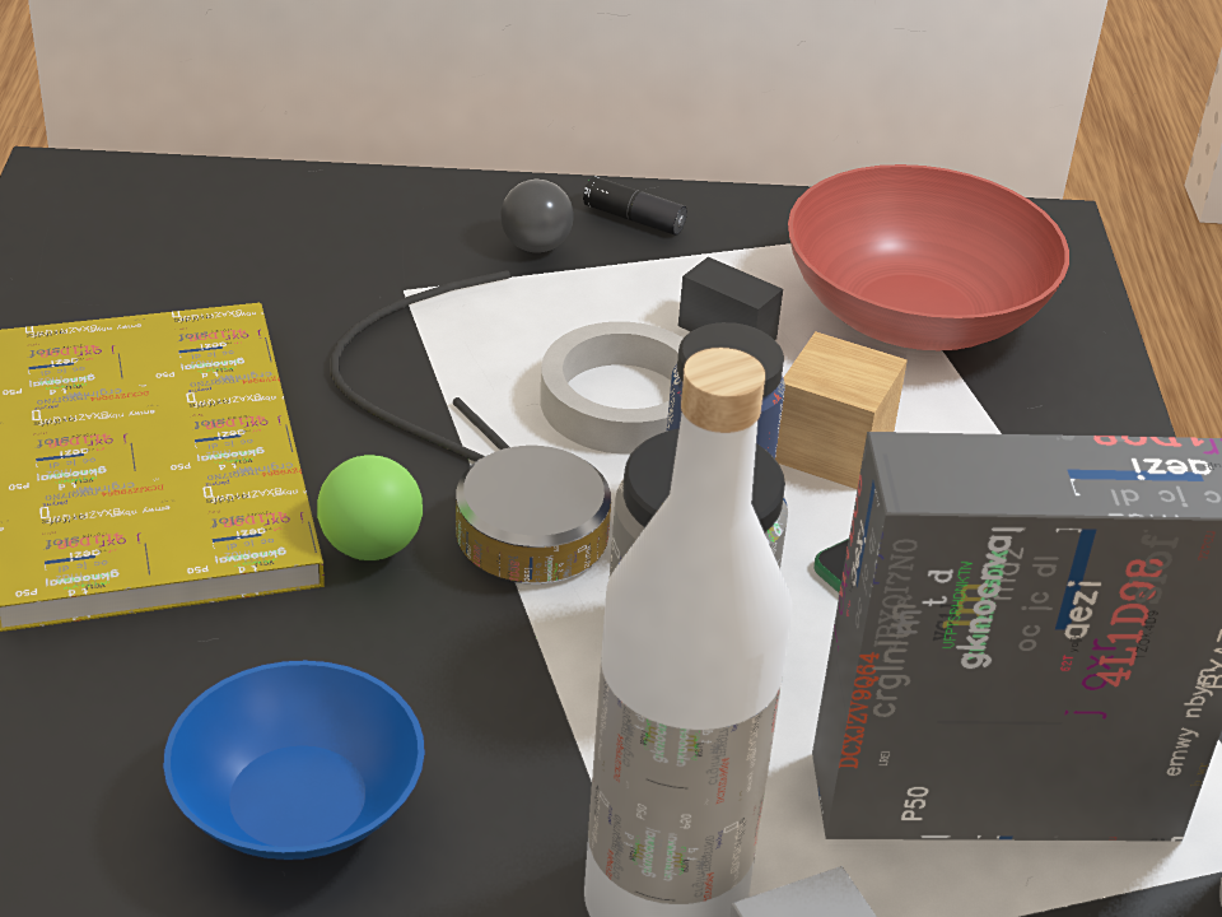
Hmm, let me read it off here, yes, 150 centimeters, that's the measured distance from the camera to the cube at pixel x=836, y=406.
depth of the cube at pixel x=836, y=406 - 150 centimeters
